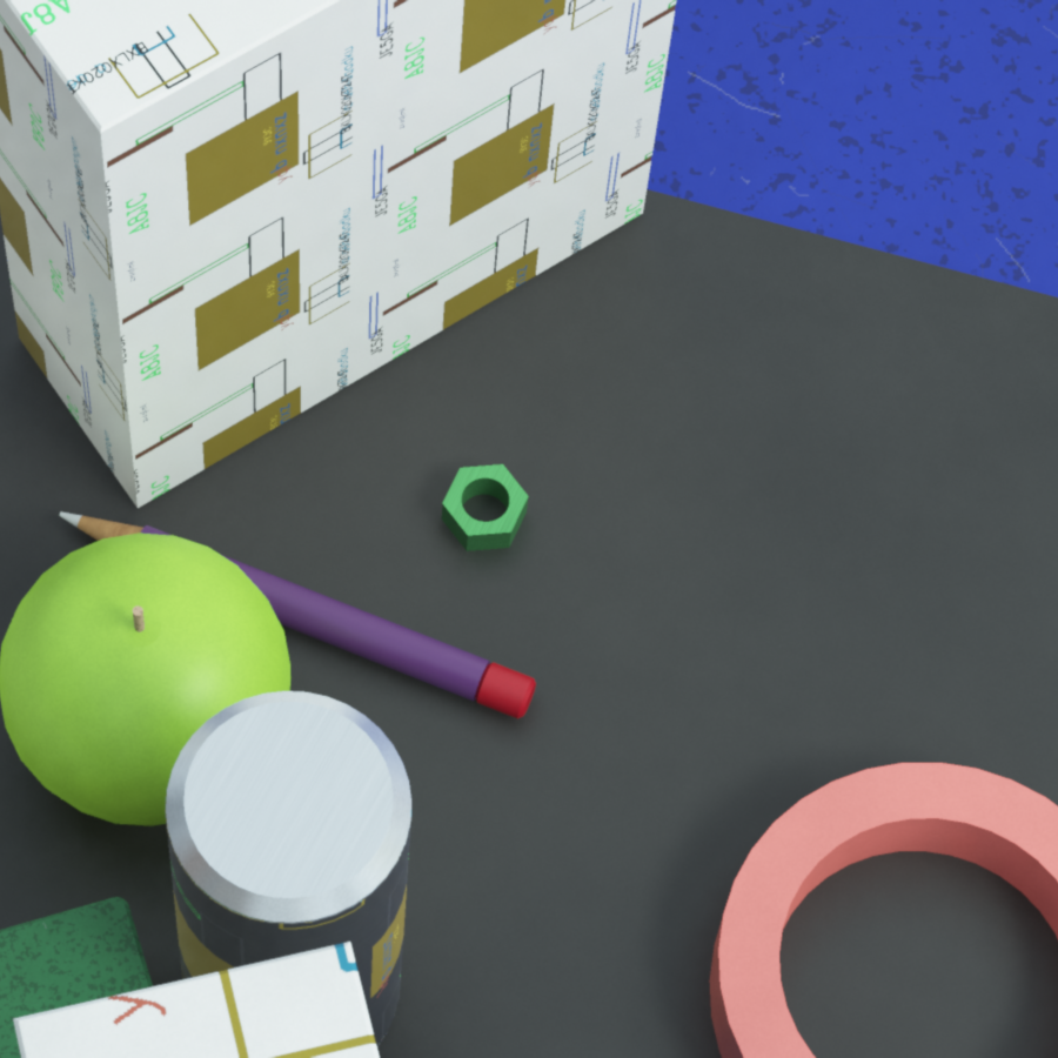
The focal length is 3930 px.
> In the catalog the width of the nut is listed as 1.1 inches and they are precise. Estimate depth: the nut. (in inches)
approximately 51.4 inches
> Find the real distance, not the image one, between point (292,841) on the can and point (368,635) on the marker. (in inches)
approximately 8 inches
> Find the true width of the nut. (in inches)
1.1 inches
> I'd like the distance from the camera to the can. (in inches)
approximately 42.4 inches
